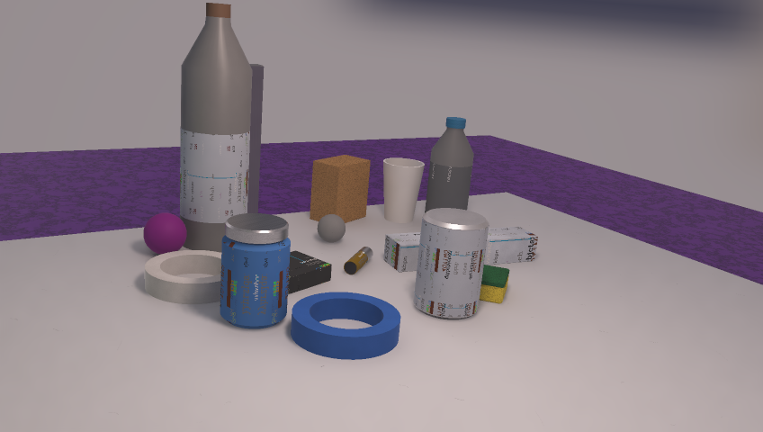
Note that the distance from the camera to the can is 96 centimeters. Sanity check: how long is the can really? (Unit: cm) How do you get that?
Distance from the camera = 96.0 cm (from the question)
Edges: (443, 319), (457, 209)
Size in pixels = √((457 - 443)² + (319 - 209)²) = 111 px
Focal length ≈ 740 px
True size = distance from the camera · size in pixels / focal length = 96.0 · 111 / 740 = 14.4 cm
